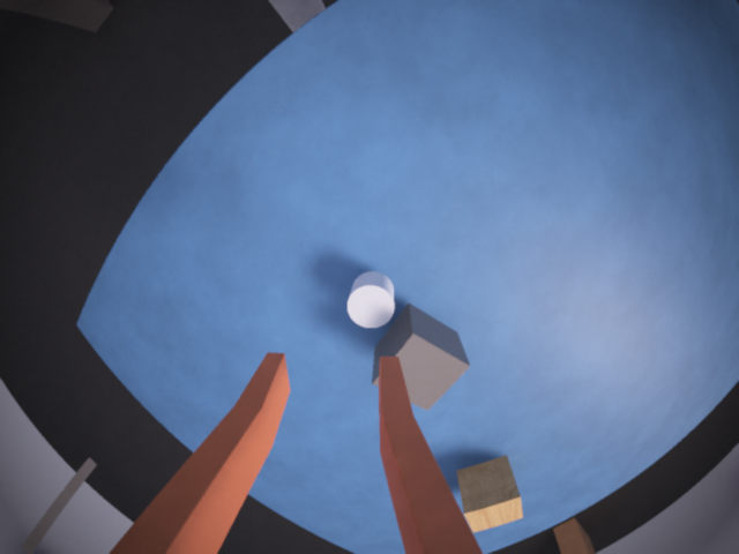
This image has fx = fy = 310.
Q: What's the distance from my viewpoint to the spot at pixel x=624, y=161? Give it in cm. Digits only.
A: 17.7
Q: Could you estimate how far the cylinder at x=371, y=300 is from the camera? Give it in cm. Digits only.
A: 19.6
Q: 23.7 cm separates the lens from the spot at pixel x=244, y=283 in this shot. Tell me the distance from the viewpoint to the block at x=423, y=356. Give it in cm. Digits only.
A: 19.4
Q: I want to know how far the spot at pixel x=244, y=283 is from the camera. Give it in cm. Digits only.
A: 23.7
